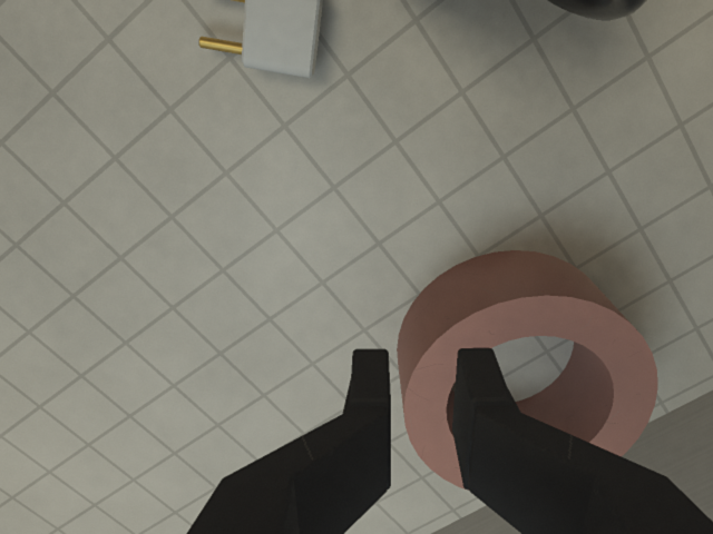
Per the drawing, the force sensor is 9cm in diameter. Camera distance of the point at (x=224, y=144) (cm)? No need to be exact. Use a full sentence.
The camera sees the point at (x=224, y=144) at a depth of 24cm.
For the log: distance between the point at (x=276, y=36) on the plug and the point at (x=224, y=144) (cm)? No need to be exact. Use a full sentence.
The vector from the point at (x=276, y=36) on the plug to the point at (x=224, y=144) has a length of 6cm.
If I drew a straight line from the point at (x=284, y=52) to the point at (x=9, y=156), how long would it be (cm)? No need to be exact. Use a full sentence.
The segment joining the point at (x=284, y=52) and the point at (x=9, y=156) has a length of 14cm.
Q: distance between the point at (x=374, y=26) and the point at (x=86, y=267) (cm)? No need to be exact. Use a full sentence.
The Euclidean distance from the point at (x=374, y=26) to the point at (x=86, y=267) measures 18cm.
